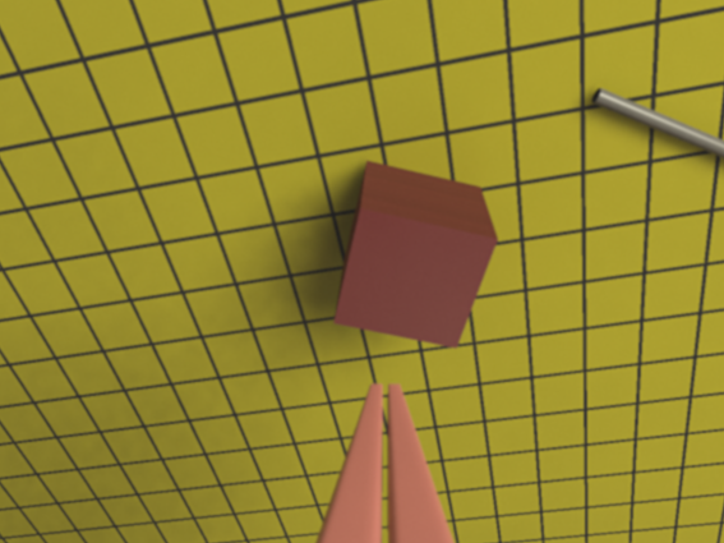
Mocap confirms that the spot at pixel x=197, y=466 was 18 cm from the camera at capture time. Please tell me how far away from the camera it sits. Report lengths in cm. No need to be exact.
Depth: 18 cm.
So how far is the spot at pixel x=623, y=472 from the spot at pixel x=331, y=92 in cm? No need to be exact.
Straight line: 14 cm.
